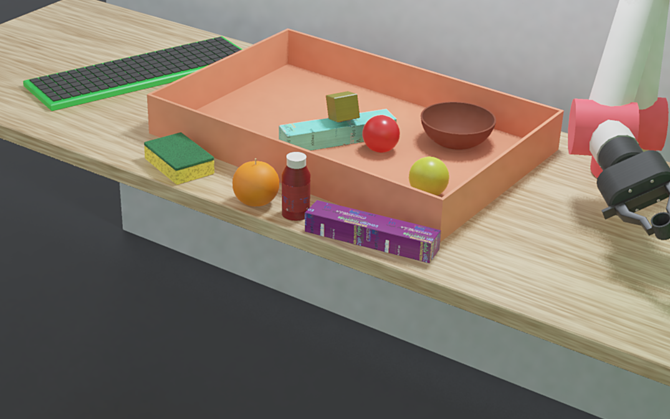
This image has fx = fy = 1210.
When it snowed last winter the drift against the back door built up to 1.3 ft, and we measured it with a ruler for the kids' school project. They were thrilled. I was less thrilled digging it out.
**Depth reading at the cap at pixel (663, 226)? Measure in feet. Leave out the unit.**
5.6

